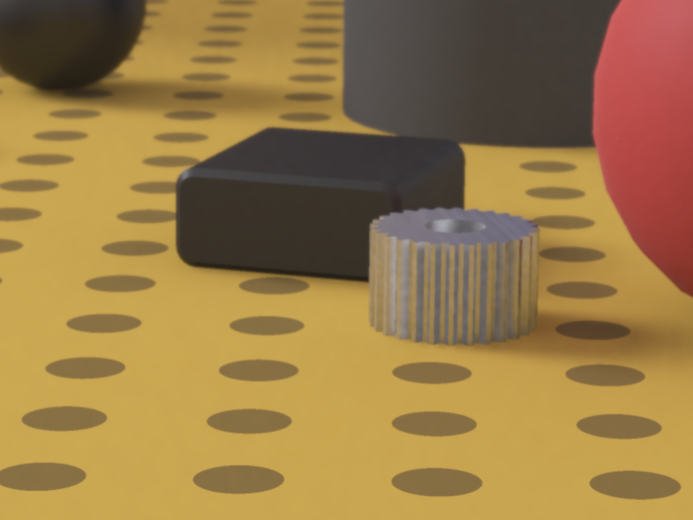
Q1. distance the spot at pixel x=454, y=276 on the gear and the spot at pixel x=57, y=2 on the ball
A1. 0.228 m

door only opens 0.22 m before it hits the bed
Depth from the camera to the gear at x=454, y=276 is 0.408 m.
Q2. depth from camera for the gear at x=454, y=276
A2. 0.408 m

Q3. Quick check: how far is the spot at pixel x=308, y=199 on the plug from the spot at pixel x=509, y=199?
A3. 0.076 m

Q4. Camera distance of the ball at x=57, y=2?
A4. 0.601 m

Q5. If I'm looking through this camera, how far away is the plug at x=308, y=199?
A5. 0.448 m

